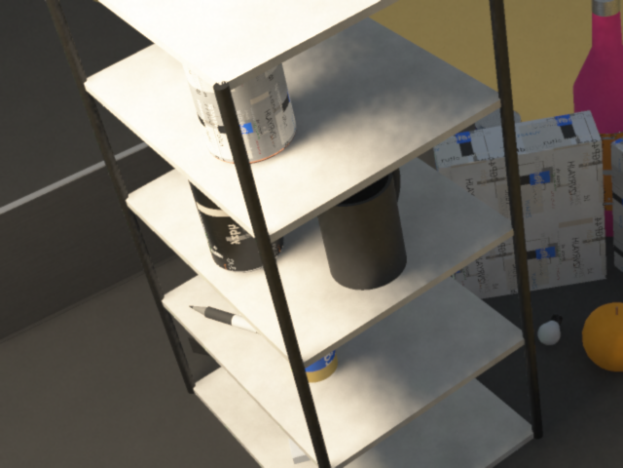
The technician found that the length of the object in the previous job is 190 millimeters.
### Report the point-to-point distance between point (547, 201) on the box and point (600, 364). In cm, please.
They're about 18 centimetres apart.

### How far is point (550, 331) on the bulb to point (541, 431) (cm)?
Around 12.7 centimetres.

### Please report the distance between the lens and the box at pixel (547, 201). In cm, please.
I'd estimate 132.7 centimetres.

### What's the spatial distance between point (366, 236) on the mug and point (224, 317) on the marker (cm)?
I'd say 27.7 centimetres.

